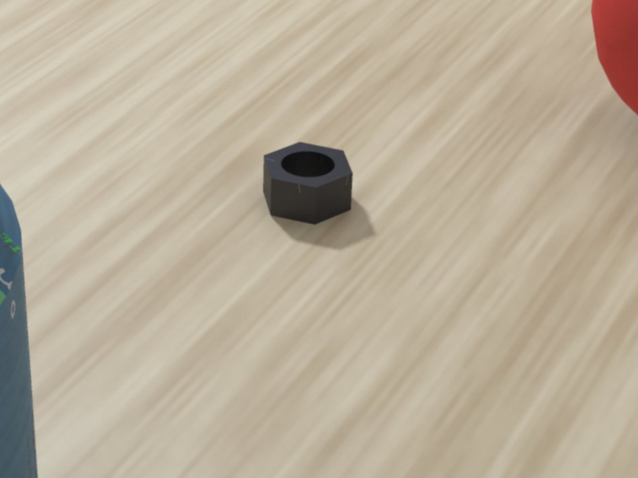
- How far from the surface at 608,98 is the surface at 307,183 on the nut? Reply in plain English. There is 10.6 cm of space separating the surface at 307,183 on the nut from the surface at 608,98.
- It's 10.6 cm.
